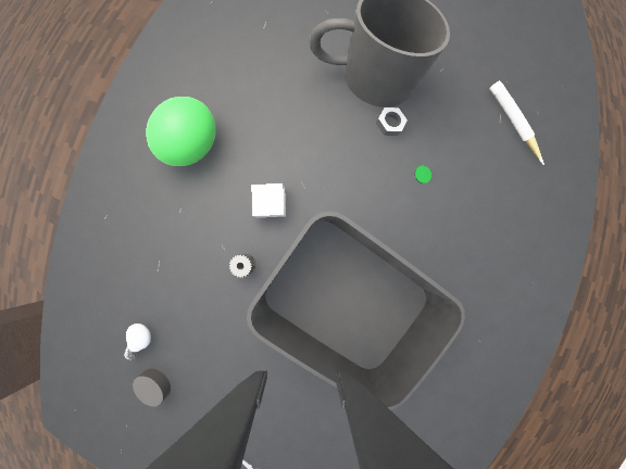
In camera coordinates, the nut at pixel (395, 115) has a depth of 27.5 cm.
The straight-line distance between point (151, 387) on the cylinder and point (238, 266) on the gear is 17 cm.
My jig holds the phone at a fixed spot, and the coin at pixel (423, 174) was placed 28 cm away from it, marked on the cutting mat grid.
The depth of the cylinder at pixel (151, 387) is 25.4 cm.
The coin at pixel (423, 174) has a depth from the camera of 28 cm.
